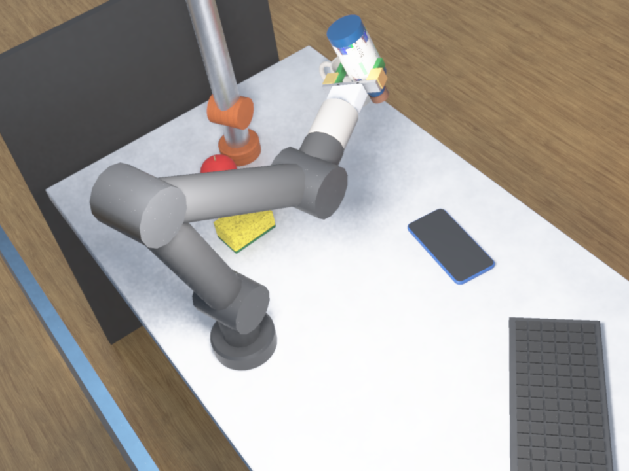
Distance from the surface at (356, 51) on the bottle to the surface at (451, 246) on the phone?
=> roughly 36.5 cm
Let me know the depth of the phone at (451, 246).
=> Its depth is about 144.9 cm.
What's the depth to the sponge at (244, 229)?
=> That's 148.9 cm.
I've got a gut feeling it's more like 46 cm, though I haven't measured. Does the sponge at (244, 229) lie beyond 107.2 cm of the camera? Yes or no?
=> yes
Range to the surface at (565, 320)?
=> The surface at (565, 320) sits about 132.1 cm away.
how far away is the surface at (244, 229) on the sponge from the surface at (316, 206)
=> About 33 cm apart.
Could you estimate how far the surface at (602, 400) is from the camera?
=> Estimated at 122.7 cm.
